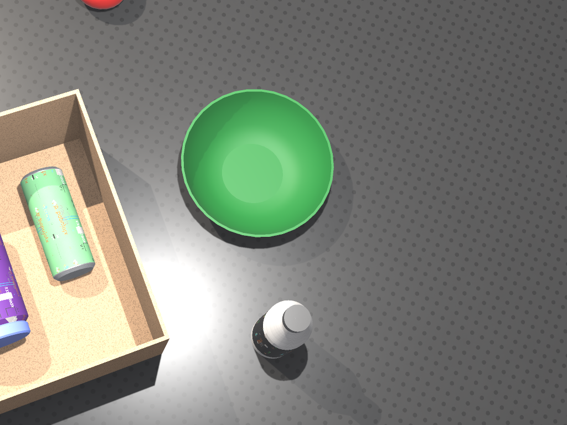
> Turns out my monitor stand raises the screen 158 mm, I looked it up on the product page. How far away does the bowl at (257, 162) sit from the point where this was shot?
1328 mm
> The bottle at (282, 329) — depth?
1132 mm
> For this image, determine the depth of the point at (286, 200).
1318 mm
